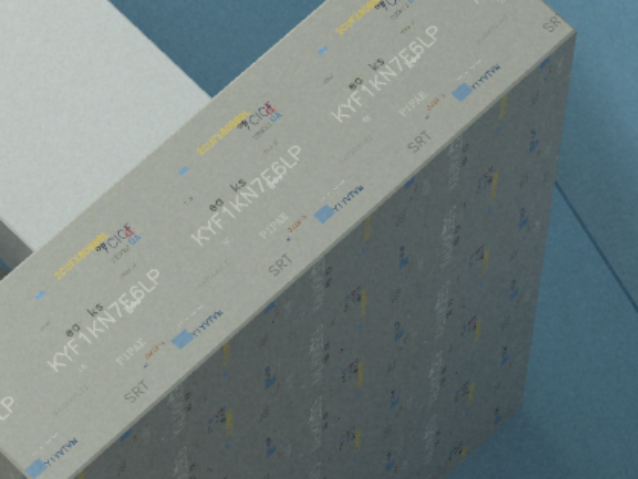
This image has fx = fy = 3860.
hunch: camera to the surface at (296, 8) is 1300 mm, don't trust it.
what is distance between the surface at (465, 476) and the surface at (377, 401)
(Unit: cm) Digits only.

13.6

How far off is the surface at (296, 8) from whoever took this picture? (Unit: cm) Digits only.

136.9

